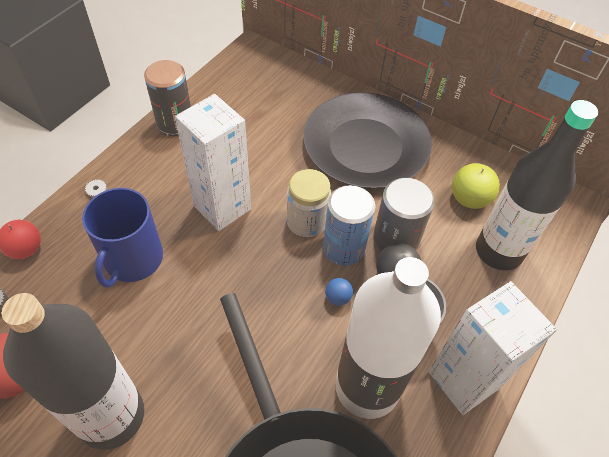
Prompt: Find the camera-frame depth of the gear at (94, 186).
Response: Approximately 93.6 centimeters.

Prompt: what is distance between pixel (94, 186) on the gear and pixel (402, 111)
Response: Approximately 55.5 centimeters.

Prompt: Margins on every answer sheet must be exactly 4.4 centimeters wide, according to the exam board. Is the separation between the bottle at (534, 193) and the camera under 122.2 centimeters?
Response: Yes.

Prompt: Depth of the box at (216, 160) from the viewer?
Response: Approximately 77.5 centimeters.

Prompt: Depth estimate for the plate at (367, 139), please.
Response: Approximately 102 centimeters.

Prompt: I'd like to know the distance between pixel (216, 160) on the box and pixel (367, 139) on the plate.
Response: Approximately 34.4 centimeters.

